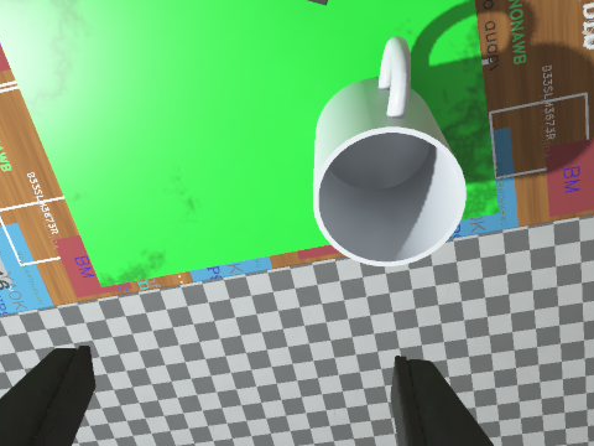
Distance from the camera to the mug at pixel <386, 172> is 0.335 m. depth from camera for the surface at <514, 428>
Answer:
1.19 m
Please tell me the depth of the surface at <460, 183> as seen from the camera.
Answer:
0.254 m
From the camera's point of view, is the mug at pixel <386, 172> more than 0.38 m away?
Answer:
No
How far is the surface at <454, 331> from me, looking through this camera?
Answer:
1.105 m
